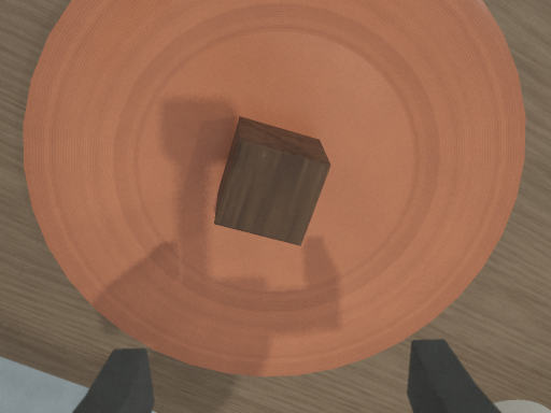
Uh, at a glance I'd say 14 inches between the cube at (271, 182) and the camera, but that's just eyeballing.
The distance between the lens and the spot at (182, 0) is 8.7 inches.
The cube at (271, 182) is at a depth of 8.7 inches.
